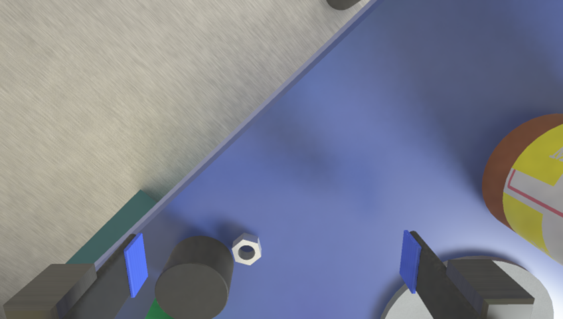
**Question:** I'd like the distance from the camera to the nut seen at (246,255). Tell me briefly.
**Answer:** Approximately 6.3 inches.

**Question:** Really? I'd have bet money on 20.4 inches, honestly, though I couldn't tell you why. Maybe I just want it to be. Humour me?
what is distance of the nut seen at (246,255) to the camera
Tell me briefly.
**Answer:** I'd say 6.3 inches.

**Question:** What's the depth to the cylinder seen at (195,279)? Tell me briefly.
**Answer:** About 5.5 inches.

